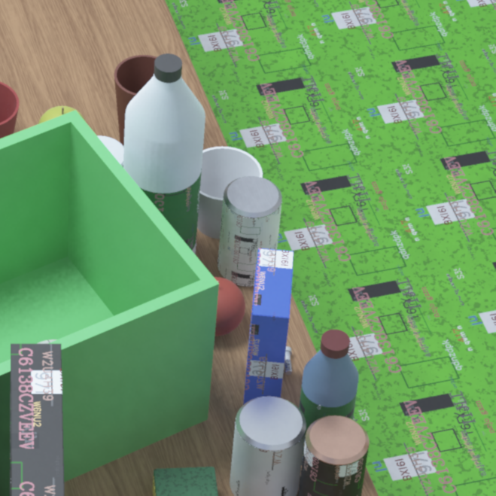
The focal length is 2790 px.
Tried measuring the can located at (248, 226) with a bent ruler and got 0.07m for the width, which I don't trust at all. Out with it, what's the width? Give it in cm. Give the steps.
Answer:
Depth ≈ 315.6 cm
Opposite edges: (220, 228), (278, 234)
Apparent size = sqrt((278 - 220)^2 + (234 - 228)^2) = 58 px
Physical size = depth * apparent size / focal length = 315.6 * 58 / 2790 = 6.6 cm
